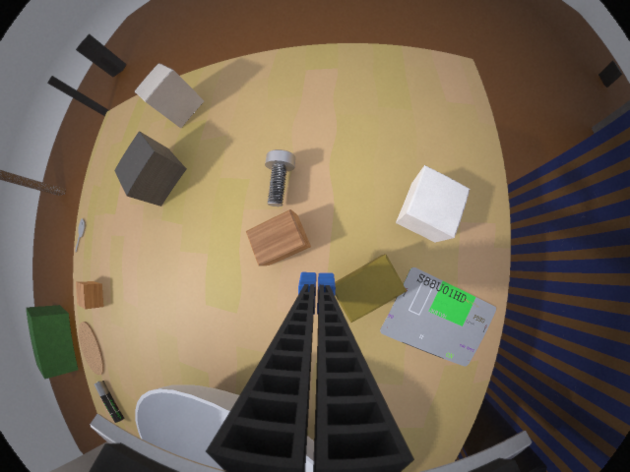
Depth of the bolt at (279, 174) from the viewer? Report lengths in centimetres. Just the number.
16.2
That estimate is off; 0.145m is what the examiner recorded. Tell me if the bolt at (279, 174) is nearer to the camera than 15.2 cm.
Yes.
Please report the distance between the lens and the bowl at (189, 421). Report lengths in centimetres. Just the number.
14.1
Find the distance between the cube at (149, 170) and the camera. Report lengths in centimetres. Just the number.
14.3
